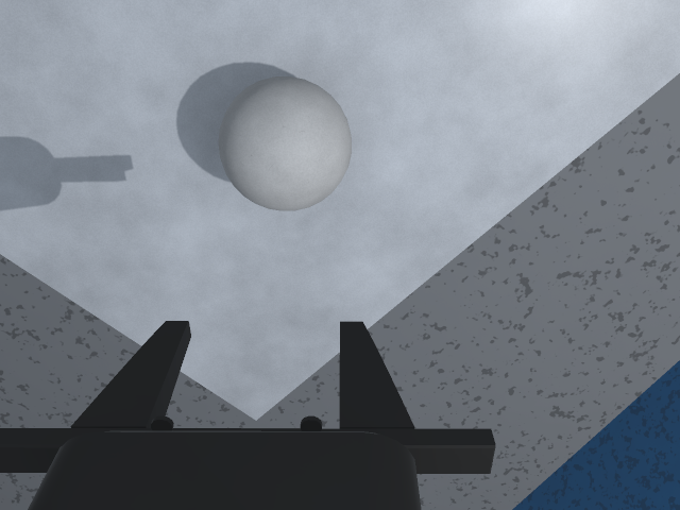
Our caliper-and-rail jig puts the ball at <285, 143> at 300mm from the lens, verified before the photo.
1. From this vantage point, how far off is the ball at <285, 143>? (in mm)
That's 300mm.
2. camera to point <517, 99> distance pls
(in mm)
367mm from the camera.
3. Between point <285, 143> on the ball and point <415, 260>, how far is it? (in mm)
Straight line: 159mm.
